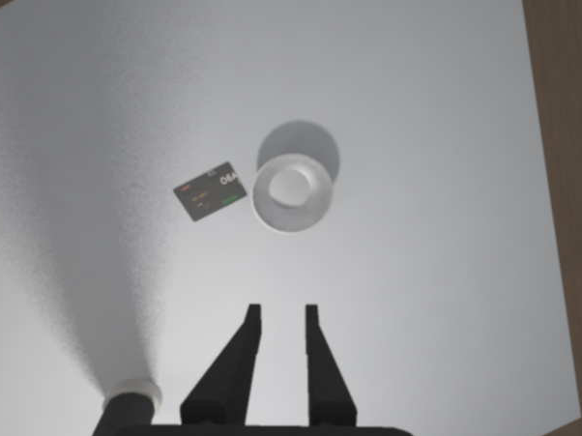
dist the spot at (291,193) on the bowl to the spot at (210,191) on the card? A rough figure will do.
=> 11 centimetres.
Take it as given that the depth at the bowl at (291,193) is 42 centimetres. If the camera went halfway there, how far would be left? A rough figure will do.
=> 21 centimetres.
